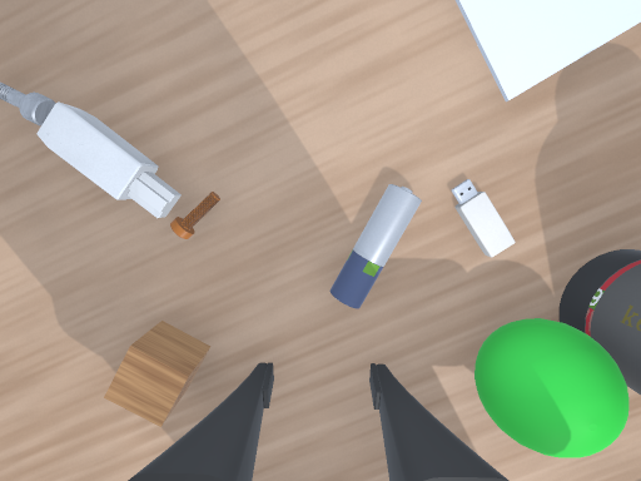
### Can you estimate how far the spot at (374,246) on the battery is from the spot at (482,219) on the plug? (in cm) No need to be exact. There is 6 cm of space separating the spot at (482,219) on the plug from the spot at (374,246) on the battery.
6 cm

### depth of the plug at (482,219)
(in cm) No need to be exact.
18 cm

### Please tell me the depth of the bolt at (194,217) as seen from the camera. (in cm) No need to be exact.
18 cm

